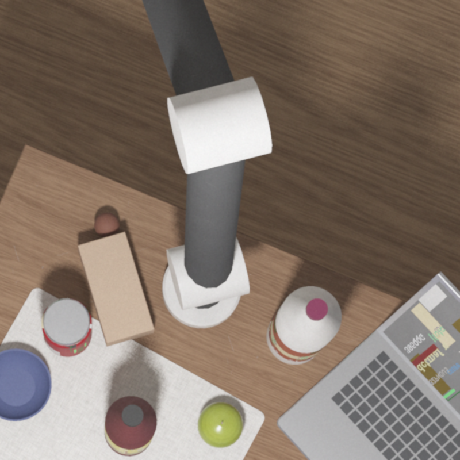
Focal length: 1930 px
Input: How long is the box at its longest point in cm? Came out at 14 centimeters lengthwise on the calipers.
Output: 14
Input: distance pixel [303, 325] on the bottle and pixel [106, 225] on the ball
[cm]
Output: 35
